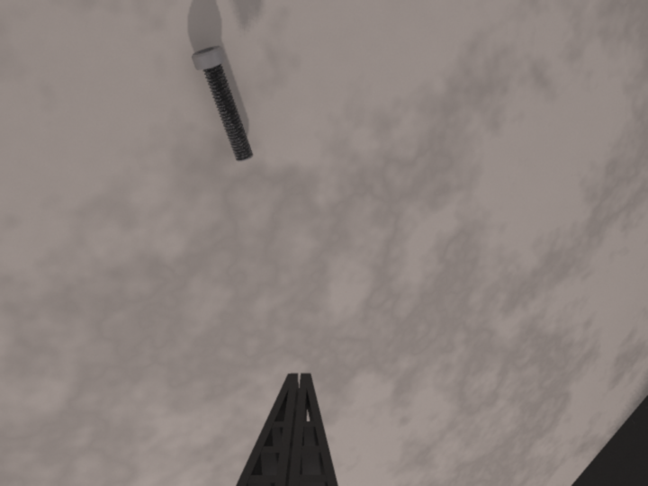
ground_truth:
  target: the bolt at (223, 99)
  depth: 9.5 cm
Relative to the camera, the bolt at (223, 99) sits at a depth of 9.5 cm.
